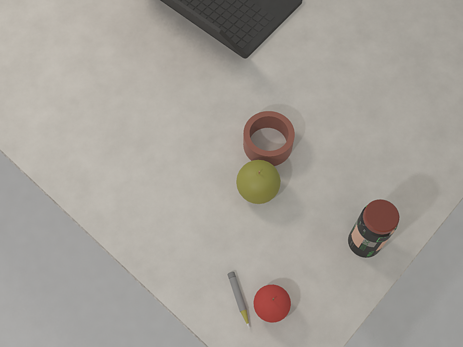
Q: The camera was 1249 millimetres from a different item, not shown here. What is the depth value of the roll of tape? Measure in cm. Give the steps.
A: True span ≈ 9.7 cm
Opposite edges: (243, 132), (292, 142)
Span in pixels = √((292 − 243)² + (142 − 132)²) = 50 px
Focal length ≈ 590 px
Distance from the camera = focal length × true span / span in pixels = 590 × 9.7 / 50 = 114.5 cm
